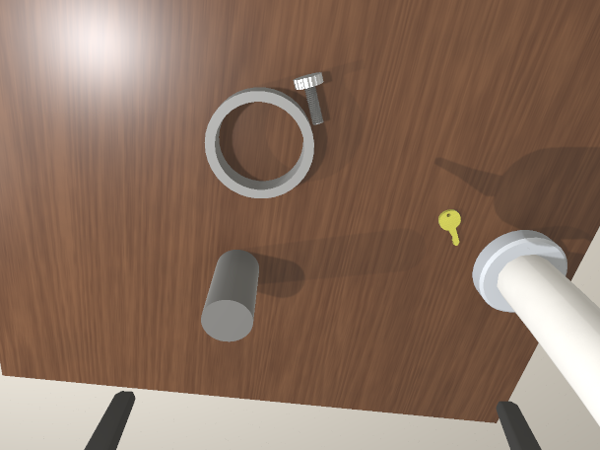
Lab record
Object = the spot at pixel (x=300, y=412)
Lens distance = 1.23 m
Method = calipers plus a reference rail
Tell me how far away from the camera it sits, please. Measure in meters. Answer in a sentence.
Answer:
The spot at pixel (x=300, y=412) sits 1.23 m from the camera.
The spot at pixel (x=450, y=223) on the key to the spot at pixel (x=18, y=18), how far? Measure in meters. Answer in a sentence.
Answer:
The spot at pixel (x=450, y=223) on the key and the spot at pixel (x=18, y=18) are 0.333 m apart.
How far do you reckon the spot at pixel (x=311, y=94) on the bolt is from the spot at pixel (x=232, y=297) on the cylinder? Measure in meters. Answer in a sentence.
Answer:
The 3D distance between the spot at pixel (x=311, y=94) on the bolt and the spot at pixel (x=232, y=297) on the cylinder comes to 0.146 m.
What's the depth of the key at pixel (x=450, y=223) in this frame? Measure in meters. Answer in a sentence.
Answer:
In camera coordinates, the key at pixel (x=450, y=223) has a depth of 0.332 m.
